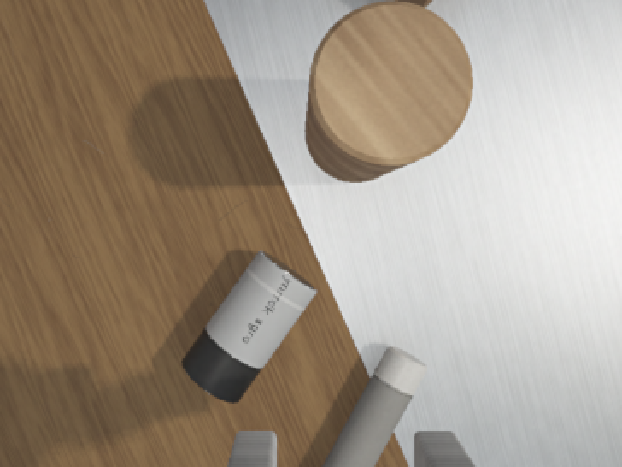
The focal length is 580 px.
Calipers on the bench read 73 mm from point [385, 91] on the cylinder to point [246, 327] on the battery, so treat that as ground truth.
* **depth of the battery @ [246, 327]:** 148 mm
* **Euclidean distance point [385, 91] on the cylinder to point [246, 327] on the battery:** 73 mm
